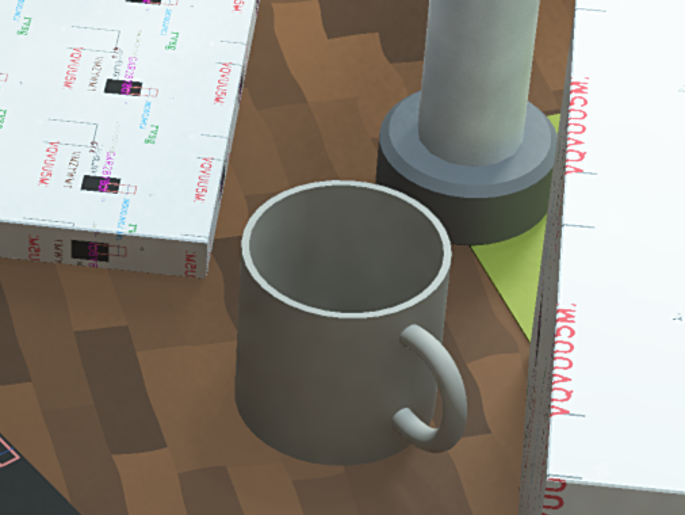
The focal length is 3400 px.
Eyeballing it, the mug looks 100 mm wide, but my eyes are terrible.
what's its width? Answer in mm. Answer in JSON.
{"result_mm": 86}
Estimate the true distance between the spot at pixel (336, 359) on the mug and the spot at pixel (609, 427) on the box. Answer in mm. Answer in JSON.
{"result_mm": 235}
